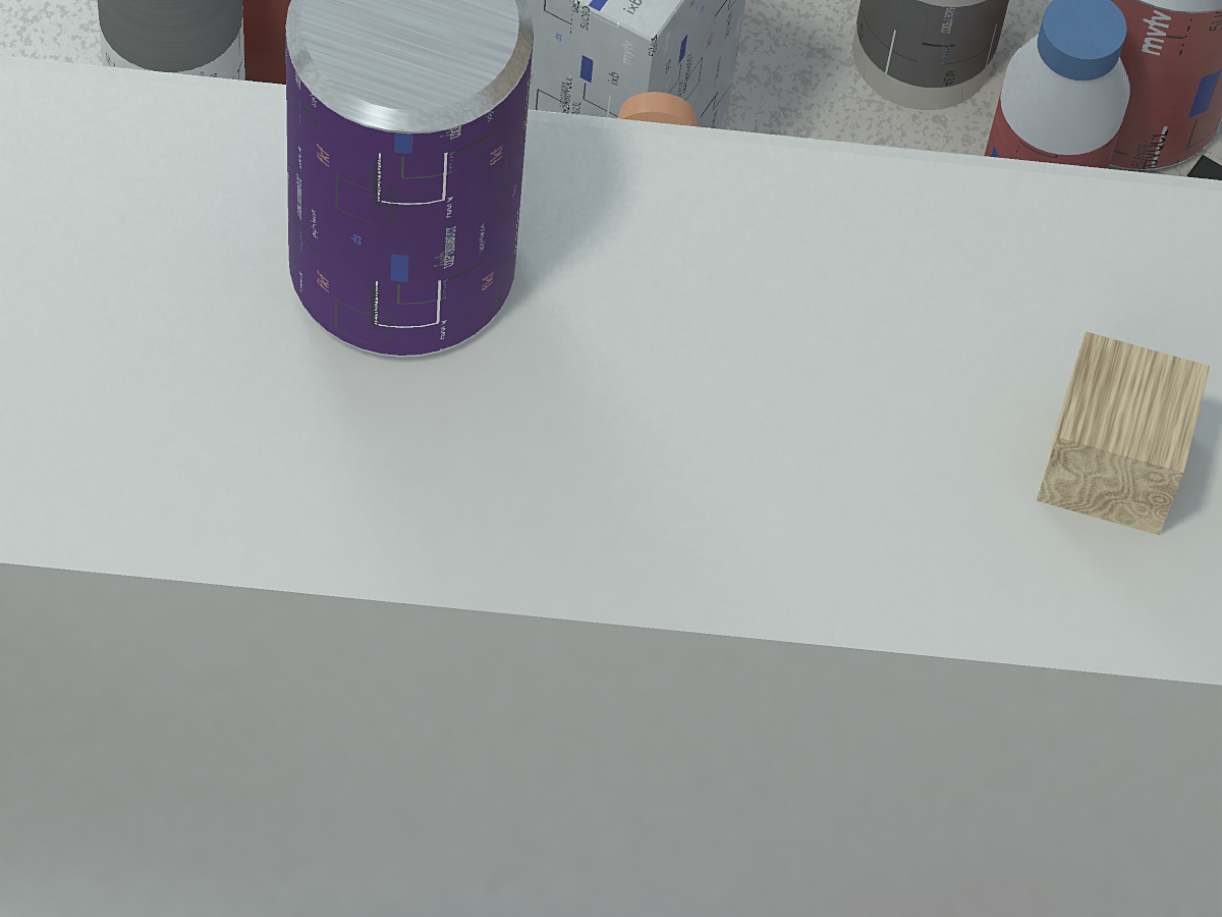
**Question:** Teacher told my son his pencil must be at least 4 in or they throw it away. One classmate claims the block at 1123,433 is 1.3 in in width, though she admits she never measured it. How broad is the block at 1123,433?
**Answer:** 1.5 in.

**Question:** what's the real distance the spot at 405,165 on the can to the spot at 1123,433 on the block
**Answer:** 8.5 in.

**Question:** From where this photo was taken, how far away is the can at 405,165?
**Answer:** 40.9 in.

